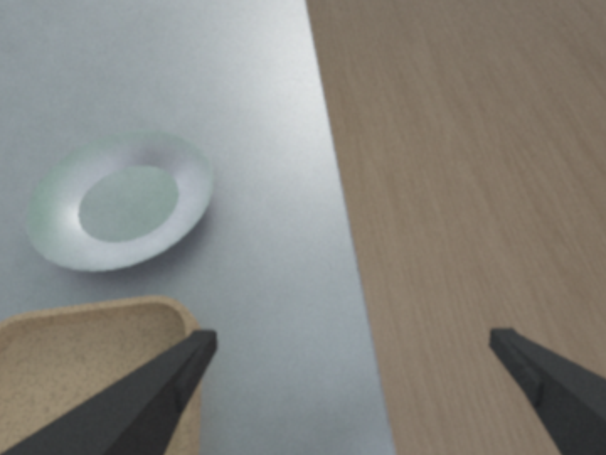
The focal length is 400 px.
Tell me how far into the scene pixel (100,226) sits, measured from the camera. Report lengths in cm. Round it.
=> Around 35cm.
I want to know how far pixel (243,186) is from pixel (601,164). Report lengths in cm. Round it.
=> 131cm or so.
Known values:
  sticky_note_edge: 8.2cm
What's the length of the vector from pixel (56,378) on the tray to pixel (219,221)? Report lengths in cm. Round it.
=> Around 16cm, point to point.
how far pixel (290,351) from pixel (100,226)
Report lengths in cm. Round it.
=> 19cm
